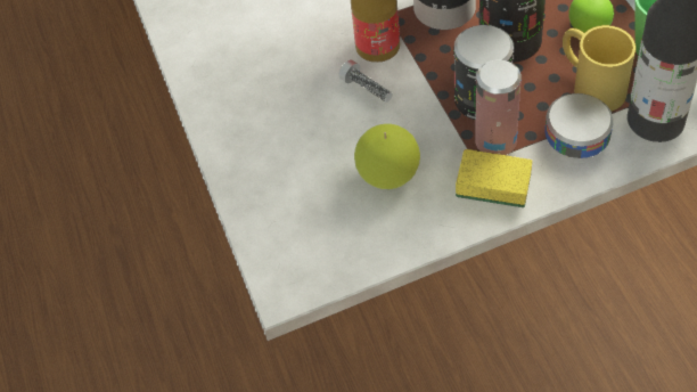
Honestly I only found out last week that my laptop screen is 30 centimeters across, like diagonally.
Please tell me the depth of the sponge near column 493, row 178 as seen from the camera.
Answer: 130 centimeters
